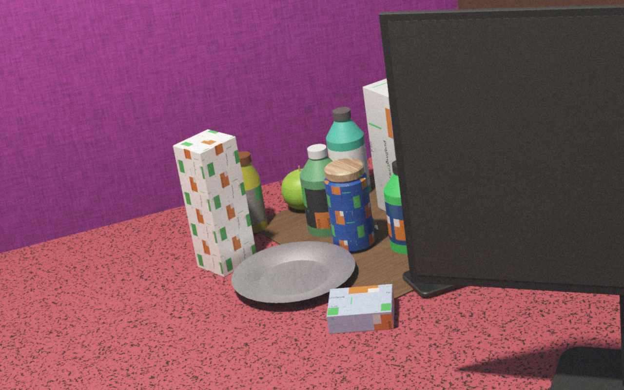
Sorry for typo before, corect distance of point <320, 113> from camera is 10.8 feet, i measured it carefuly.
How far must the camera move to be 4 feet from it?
6.8 feet

